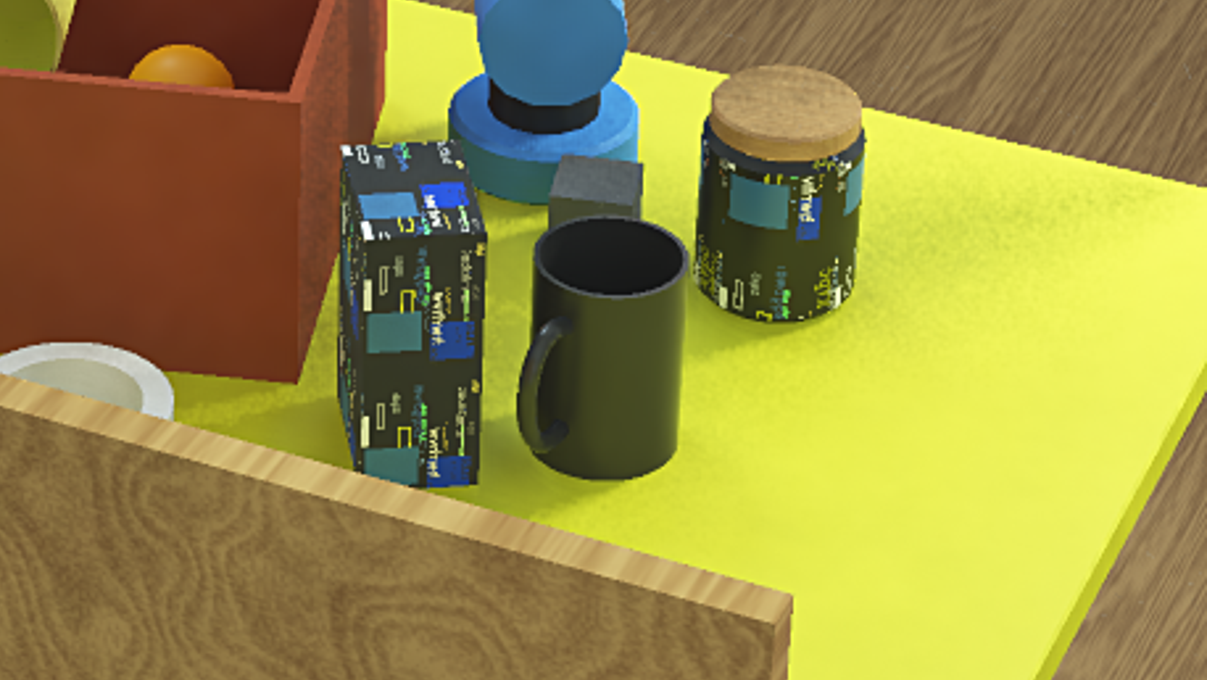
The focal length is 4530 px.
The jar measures 0.08 meters across.
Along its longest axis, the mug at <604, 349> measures 0.13 meters.
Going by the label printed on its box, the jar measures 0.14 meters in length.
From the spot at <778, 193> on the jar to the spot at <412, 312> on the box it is 0.25 meters.
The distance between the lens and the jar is 2.44 meters.
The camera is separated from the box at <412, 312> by 2.29 meters.
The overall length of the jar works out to 0.14 meters.
